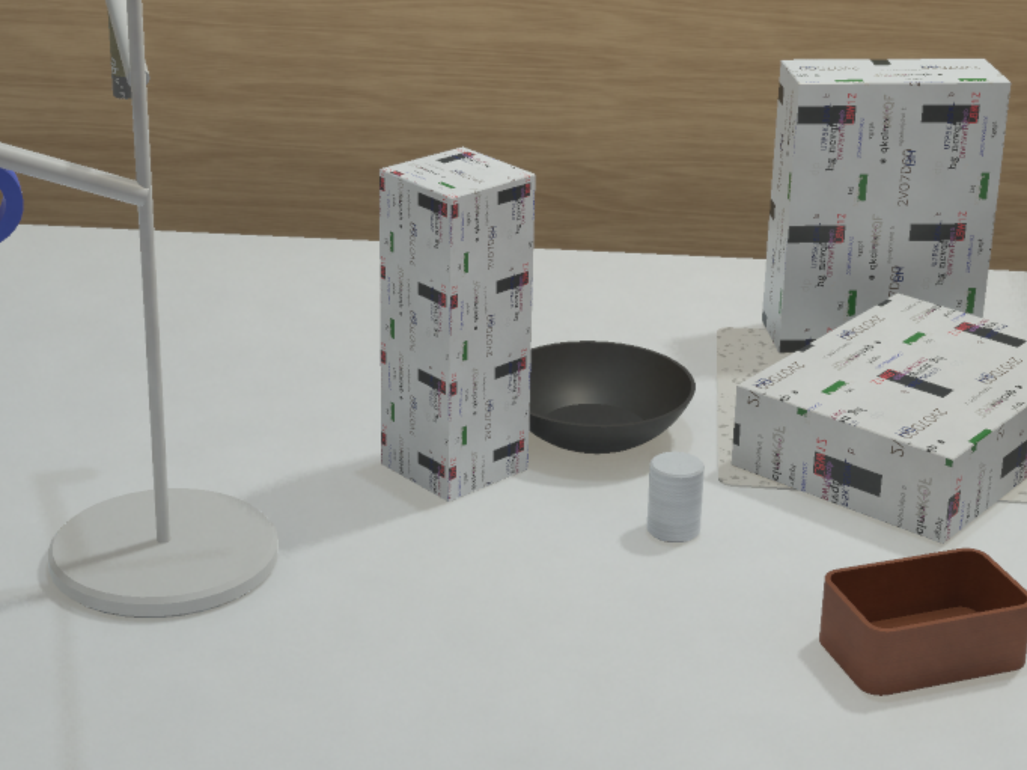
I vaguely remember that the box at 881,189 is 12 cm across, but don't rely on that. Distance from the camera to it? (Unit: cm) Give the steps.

Actual size ≈ 16.5 cm
Opposite edges: (772, 197), (994, 213)
Apparent size = √((994 - 772)² + (213 - 197)²) = 223 px
Focal length ≈ 1980 px
Distance = focal length · actual size / apparent size = 1980 · 16.5 / 223 = 146.5 cm
